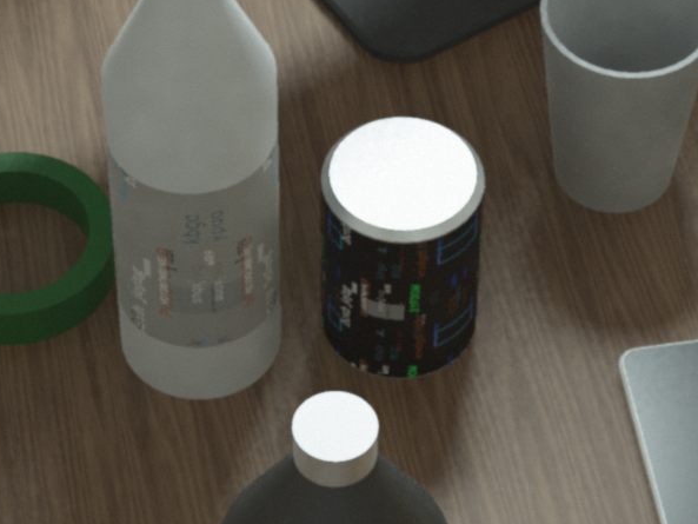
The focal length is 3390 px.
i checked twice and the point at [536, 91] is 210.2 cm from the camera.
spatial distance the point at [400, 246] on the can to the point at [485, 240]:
17.4 cm
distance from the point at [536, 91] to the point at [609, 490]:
30.3 cm
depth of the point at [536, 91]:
210.2 cm
